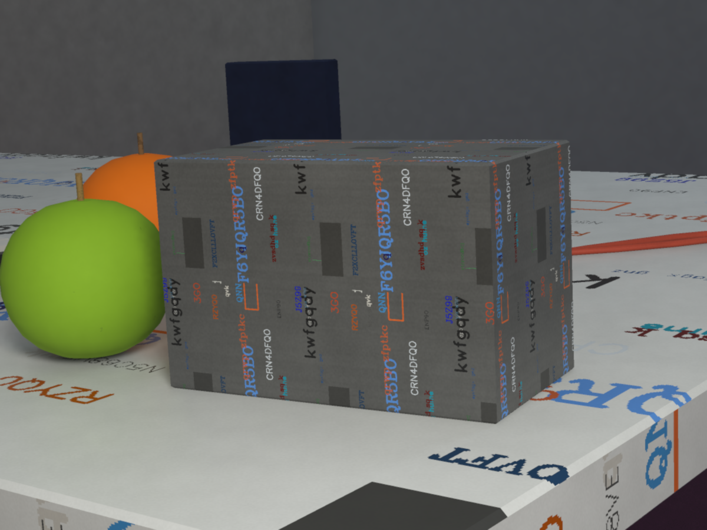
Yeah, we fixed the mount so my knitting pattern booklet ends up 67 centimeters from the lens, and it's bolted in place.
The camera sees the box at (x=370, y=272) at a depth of 40.7 centimeters.
